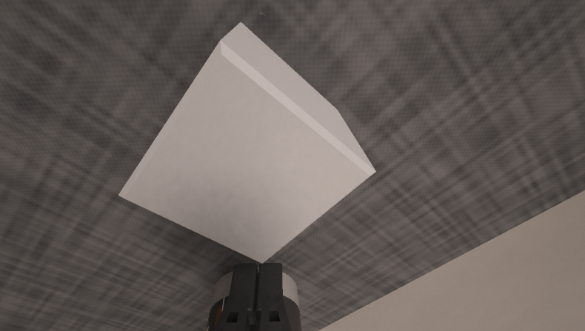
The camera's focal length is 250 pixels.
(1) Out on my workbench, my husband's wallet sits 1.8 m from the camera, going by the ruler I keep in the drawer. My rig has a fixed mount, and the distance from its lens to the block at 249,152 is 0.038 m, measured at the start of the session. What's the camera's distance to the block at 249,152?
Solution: 0.038 m.
